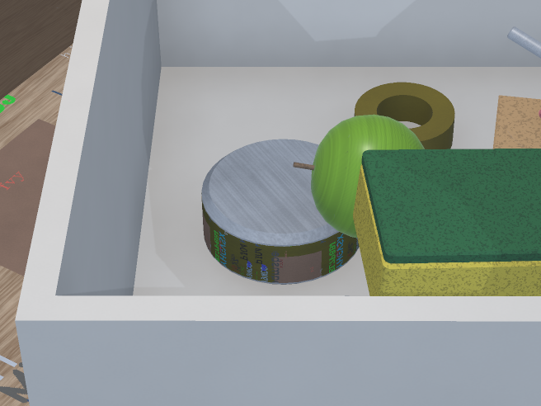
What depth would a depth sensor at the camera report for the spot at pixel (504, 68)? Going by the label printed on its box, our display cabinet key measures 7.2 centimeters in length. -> About 90 centimeters
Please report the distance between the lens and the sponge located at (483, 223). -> About 58.5 centimeters
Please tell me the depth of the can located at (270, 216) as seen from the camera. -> About 74.3 centimeters
